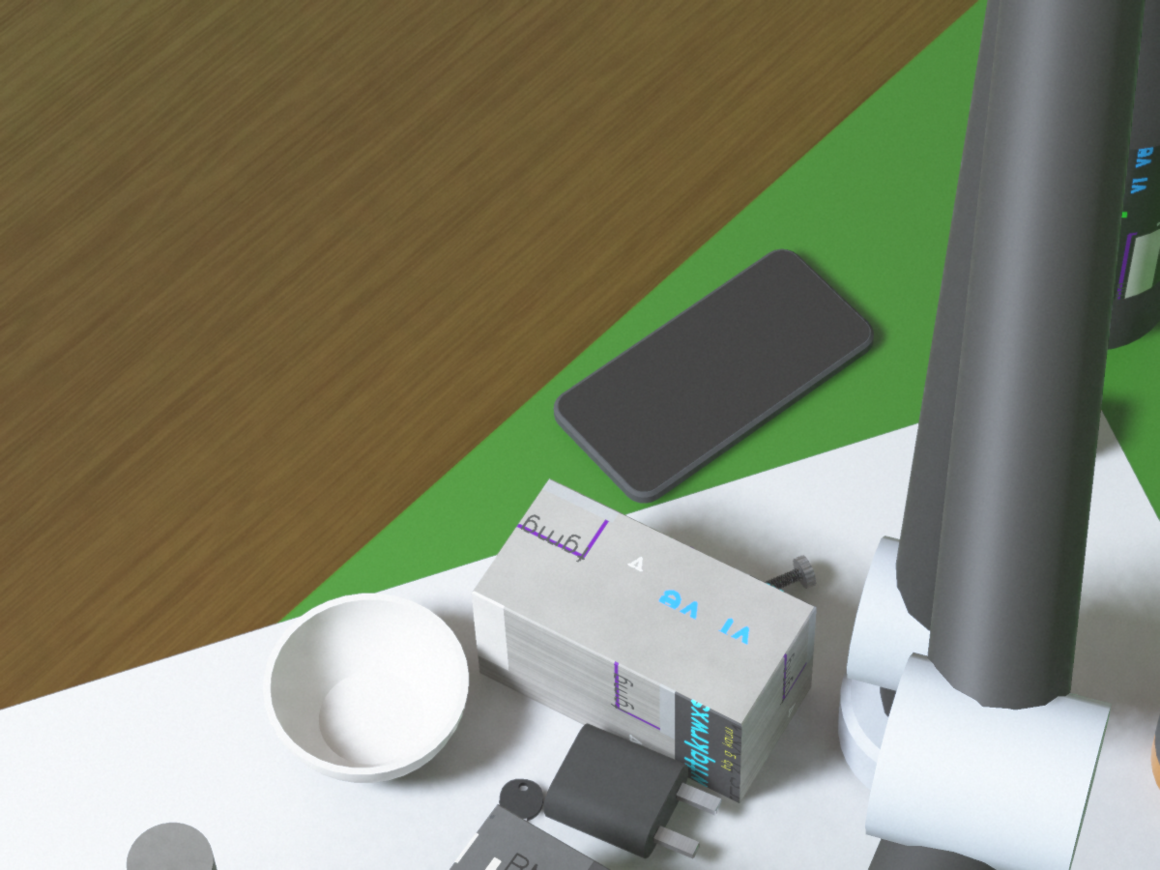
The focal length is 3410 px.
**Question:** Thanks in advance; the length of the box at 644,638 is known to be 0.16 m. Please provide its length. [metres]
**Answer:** 0.16 m

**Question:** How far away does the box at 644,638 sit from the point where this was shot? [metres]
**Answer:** 1.55 m

